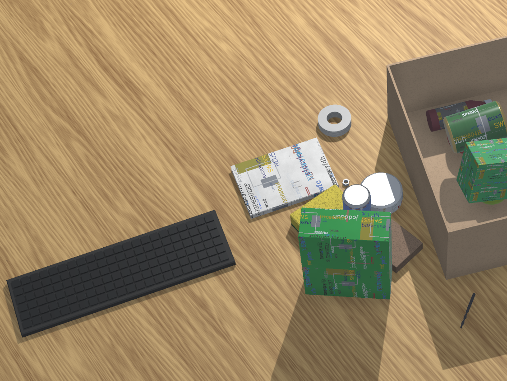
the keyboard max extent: 0.43 m
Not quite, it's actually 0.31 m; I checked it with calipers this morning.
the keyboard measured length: 0.31 m
